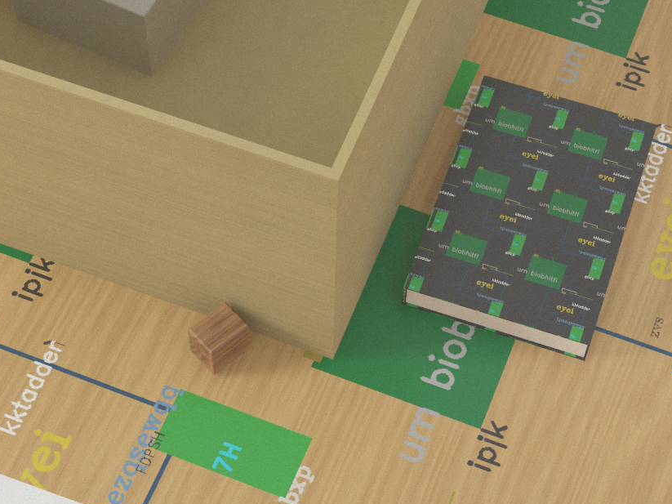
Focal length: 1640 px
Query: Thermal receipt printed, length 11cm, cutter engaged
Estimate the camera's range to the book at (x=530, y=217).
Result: That's 114.7cm.
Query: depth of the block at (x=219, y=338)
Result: Somewhere near 108.3cm.
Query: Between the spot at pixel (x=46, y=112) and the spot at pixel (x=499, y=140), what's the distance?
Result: About 35.2cm, straight-line.
